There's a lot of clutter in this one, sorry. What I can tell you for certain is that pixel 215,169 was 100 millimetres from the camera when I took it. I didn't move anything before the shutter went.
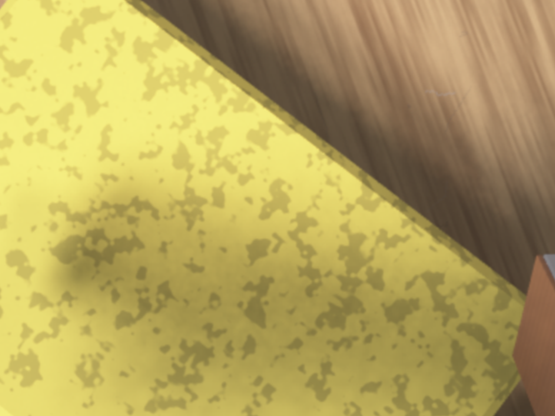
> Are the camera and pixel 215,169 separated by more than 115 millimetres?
no
